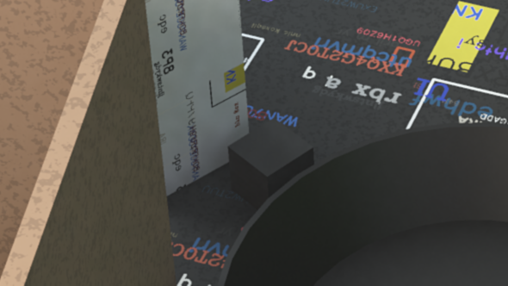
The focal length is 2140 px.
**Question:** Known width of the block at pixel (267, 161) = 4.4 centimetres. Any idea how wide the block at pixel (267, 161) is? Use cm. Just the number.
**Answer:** 4.4

